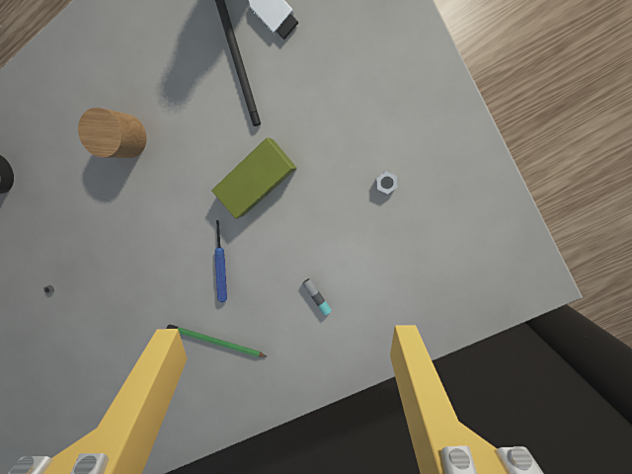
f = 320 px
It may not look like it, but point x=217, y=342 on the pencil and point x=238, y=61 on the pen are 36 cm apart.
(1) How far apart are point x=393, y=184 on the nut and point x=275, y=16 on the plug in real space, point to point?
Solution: Between point x=393, y=184 on the nut and point x=275, y=16 on the plug, the distance is 22.4 cm.
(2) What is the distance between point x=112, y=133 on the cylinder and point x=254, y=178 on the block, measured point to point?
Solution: The direct distance between point x=112, y=133 on the cylinder and point x=254, y=178 on the block works out to 16.9 cm.
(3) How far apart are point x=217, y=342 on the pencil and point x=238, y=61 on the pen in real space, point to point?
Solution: Measured in 3D, the distance from point x=217, y=342 on the pencil to point x=238, y=61 on the pen is 36 cm.
